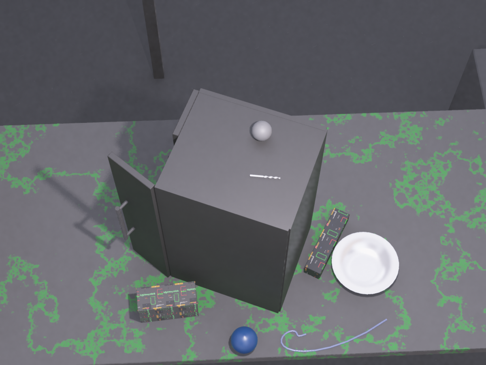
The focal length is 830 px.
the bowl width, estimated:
0.17 metres
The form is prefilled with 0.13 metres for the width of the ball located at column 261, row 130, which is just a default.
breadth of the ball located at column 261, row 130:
0.04 metres
